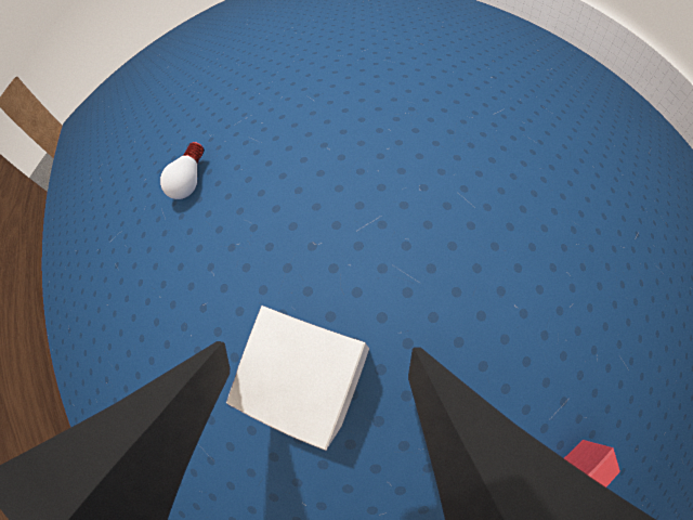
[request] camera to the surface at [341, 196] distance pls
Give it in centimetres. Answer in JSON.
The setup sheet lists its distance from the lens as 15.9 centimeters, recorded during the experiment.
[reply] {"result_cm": 15.9}
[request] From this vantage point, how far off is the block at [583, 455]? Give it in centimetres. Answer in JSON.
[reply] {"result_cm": 7.6}
